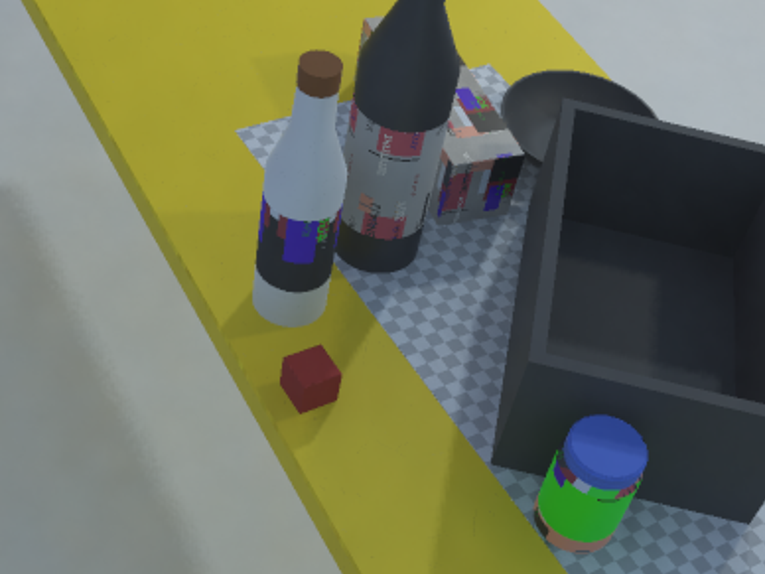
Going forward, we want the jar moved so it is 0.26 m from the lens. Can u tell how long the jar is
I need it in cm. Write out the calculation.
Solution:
Distance from the camera: about 87.5 cm
Opposite edges: (558, 547), (622, 420)
Apparent size = sqrt((622 - 558)^2 + (547 - 420)^2) = 142 px
Focal length: about 1260 px
True size = distance from the camera * apparent size / focal length = 87.5 * 142 / 1260 = 9.9 cm
